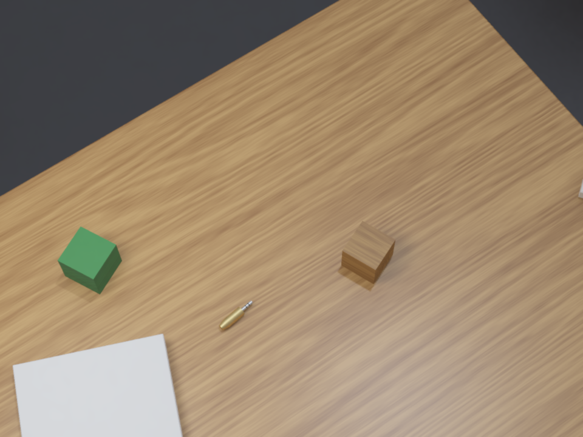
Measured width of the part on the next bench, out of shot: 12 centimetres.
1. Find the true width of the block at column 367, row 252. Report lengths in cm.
roughly 4.4 centimetres
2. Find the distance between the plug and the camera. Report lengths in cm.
116.9 centimetres, roughly.
